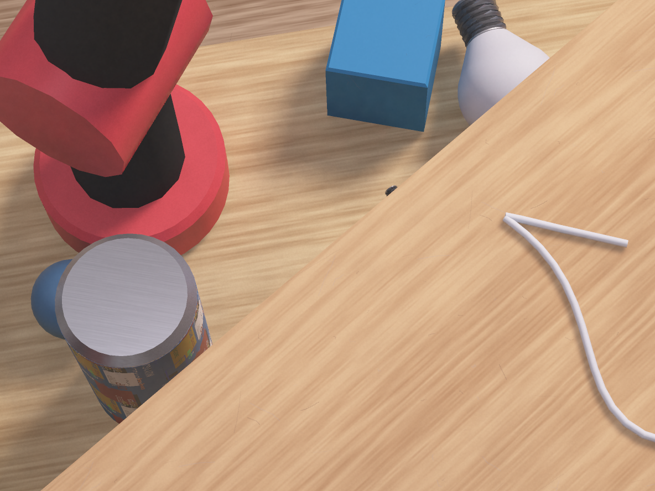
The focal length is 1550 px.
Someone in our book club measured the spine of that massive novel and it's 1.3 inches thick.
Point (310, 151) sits 34.5 inches from the camera.
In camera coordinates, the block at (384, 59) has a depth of 32.9 inches.
